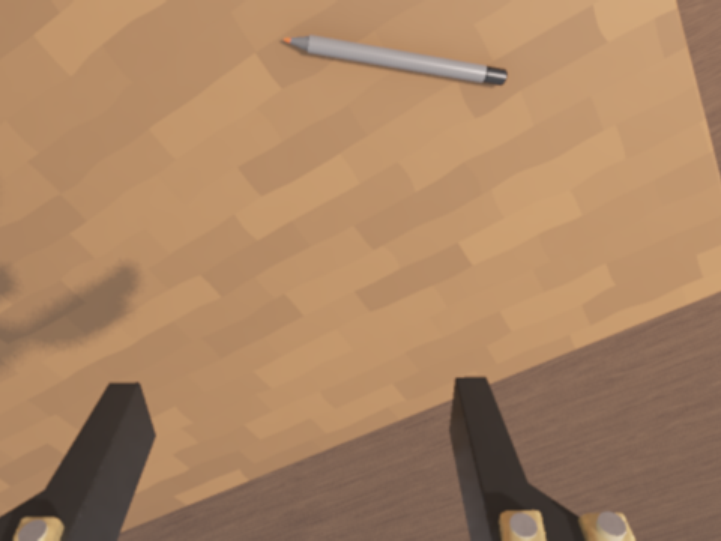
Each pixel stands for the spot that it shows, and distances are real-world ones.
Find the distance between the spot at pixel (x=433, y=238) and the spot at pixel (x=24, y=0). 30.7 centimetres
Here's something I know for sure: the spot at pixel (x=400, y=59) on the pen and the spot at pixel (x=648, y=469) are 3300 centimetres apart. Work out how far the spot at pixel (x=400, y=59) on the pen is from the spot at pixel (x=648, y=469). About 176.2 centimetres, going by the photo. Is 3300 centimetres a typo?
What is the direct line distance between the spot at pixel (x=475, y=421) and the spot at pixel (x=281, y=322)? 36.5 centimetres
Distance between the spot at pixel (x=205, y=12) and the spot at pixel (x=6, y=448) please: 48.7 centimetres
